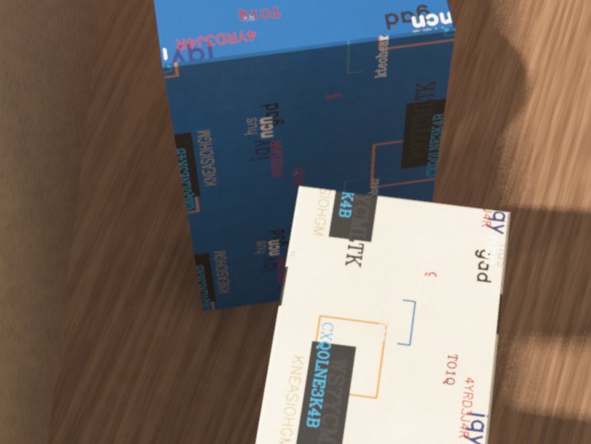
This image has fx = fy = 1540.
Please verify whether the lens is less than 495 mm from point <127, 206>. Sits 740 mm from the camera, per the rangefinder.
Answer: Nope.
